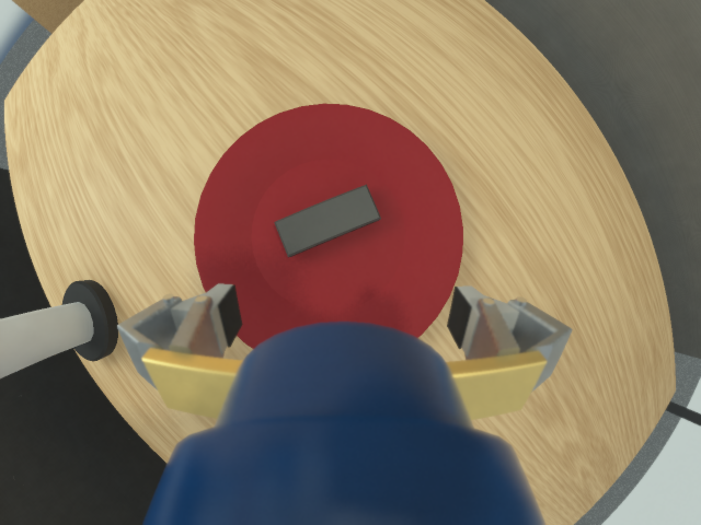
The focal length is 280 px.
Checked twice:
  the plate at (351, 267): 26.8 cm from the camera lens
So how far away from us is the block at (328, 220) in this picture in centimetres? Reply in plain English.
That's 24.7 cm.
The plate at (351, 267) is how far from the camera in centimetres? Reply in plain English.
You said it's 26.8 cm.
